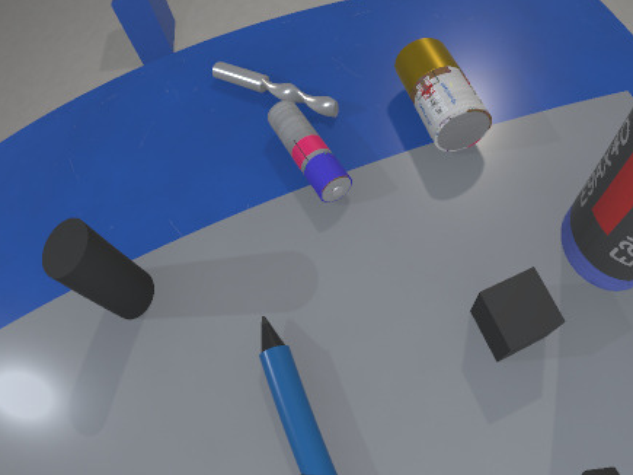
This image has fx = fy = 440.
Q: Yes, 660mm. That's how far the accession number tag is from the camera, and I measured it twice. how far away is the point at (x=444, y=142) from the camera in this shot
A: The camera sees the point at (x=444, y=142) at a depth of 216mm.
